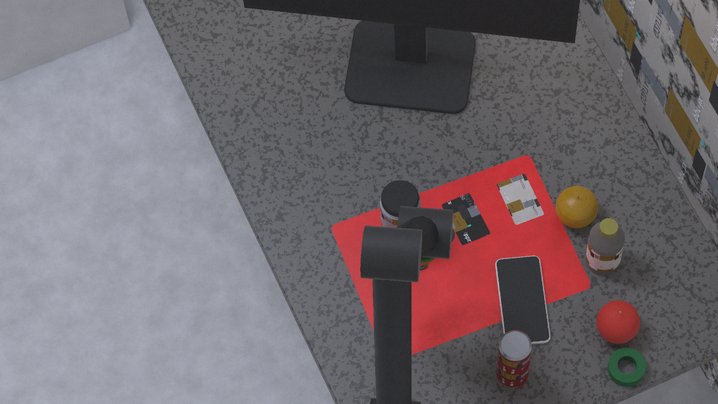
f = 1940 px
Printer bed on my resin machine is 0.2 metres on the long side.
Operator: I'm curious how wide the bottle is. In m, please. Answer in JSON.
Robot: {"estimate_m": 0.06}
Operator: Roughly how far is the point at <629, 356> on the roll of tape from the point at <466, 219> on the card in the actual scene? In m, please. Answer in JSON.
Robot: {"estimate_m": 0.37}
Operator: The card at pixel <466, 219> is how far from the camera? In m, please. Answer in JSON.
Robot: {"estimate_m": 3.33}
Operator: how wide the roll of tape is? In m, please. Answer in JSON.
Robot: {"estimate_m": 0.06}
